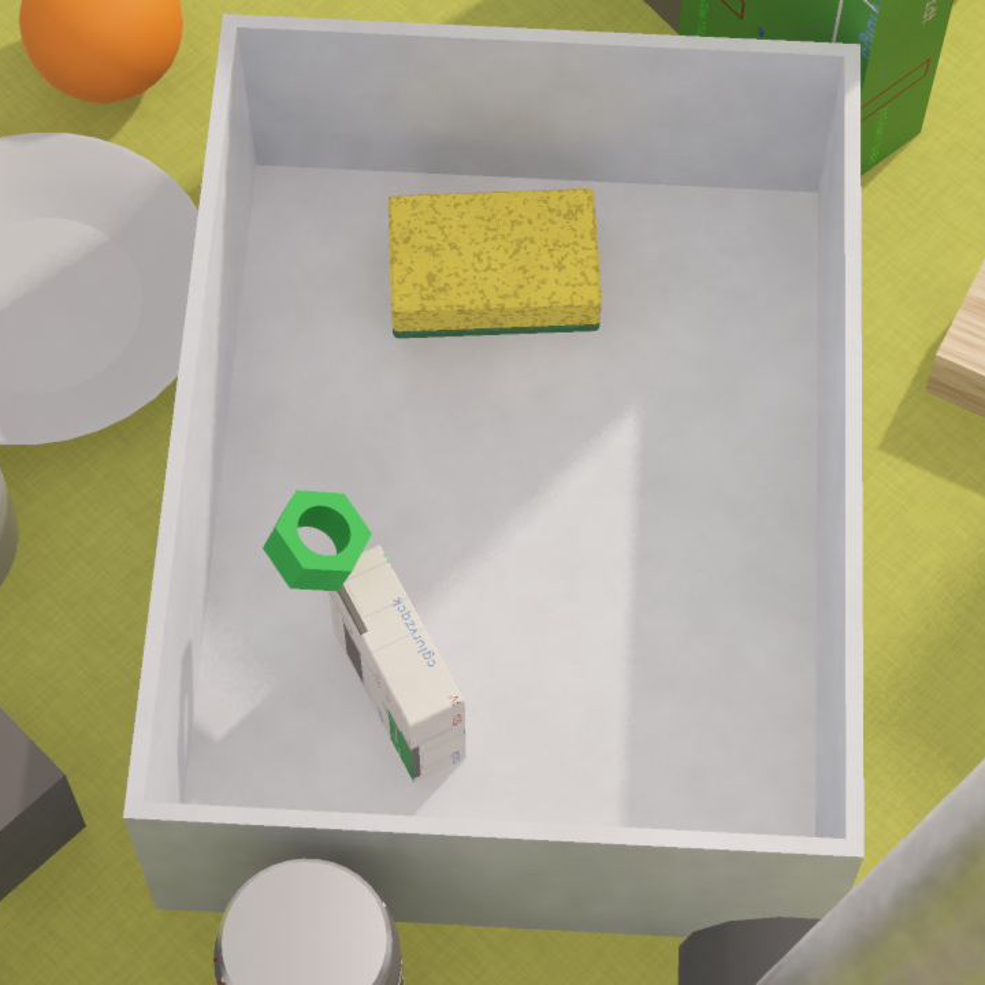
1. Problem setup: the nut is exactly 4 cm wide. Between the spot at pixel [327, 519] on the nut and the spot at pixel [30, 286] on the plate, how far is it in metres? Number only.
0.255
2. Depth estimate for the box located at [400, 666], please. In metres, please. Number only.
1.236
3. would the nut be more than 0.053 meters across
nope
